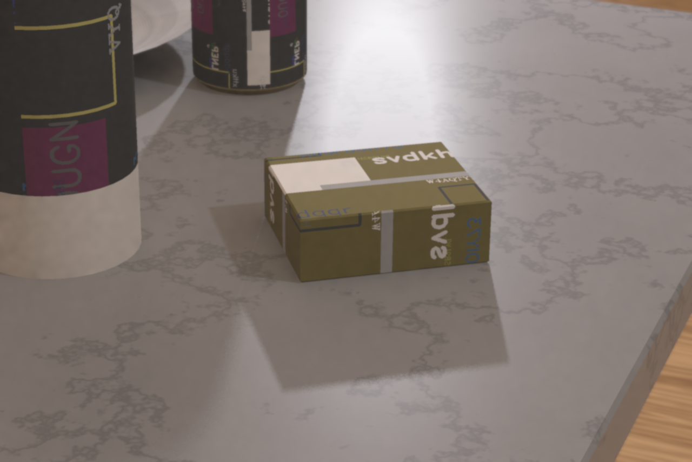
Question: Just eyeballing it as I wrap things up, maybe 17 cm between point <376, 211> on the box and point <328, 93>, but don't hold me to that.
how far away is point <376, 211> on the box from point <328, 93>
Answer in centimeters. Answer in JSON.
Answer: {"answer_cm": 23.4}

